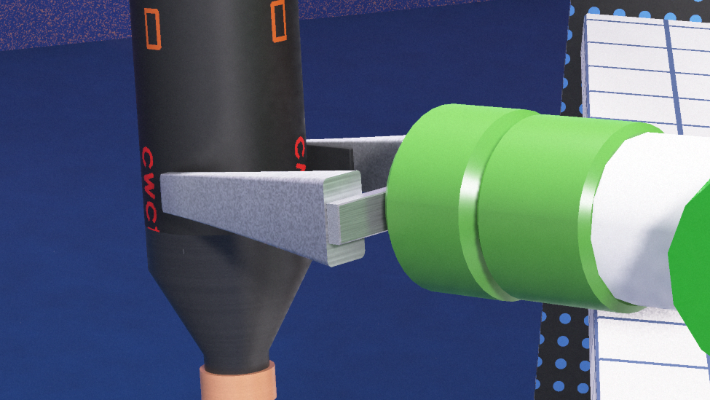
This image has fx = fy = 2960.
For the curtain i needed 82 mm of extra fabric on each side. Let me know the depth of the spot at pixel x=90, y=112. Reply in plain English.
Maybe 3953 mm.
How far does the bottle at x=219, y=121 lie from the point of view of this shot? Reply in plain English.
It's about 1121 mm away.
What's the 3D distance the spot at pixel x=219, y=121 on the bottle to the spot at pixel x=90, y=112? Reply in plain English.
Approximately 2849 mm.
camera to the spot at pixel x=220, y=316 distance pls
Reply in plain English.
Roughly 1145 mm.
